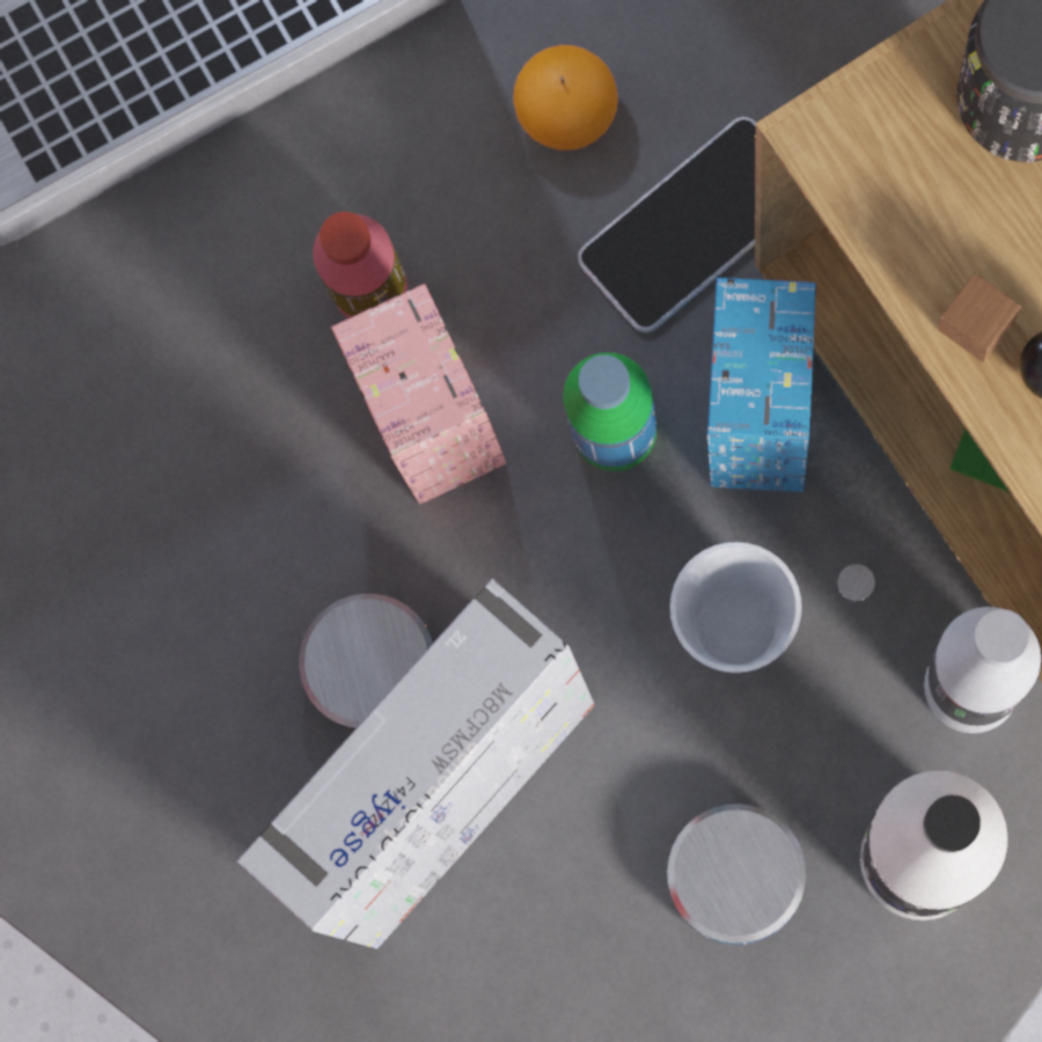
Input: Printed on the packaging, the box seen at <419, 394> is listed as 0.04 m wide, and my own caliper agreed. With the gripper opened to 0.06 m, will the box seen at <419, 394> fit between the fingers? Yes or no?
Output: Yes.
